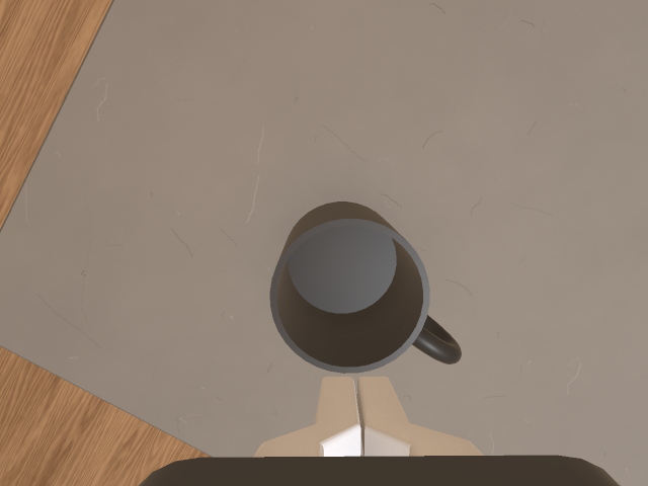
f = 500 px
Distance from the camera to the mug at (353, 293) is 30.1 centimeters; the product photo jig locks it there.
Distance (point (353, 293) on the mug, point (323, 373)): 5.6 centimeters
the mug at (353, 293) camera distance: 30.1 centimeters
